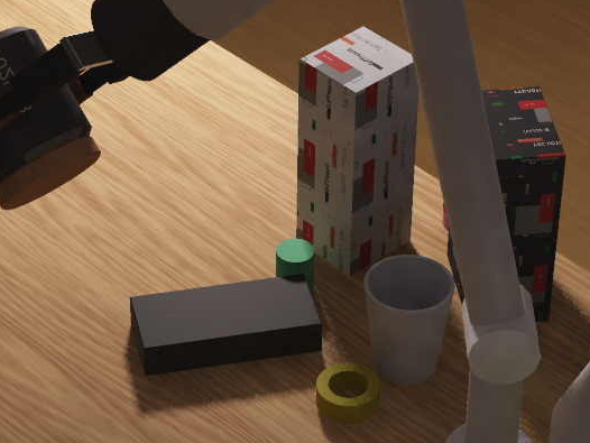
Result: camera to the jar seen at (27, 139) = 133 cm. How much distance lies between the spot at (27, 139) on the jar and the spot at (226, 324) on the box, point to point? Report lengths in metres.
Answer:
0.35
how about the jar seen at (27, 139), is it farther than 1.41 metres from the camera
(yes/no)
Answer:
No
